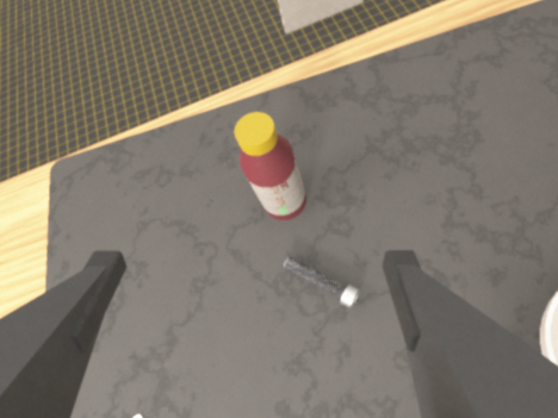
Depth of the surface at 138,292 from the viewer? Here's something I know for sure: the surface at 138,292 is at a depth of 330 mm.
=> That's 330 mm.
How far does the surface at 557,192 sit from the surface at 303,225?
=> It comes to 210 mm.
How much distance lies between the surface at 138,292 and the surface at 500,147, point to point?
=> It comes to 348 mm.
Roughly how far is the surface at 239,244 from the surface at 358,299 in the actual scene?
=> It comes to 115 mm.
